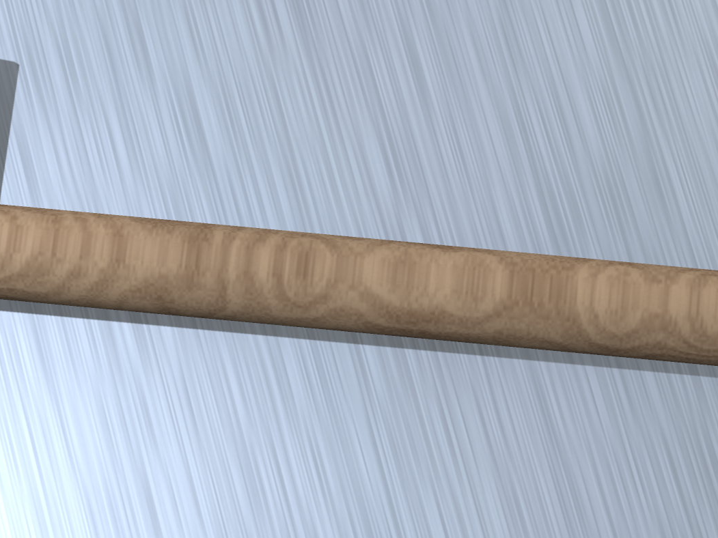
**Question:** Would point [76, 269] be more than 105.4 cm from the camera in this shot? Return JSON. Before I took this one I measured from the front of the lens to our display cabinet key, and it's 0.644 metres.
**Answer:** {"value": false}

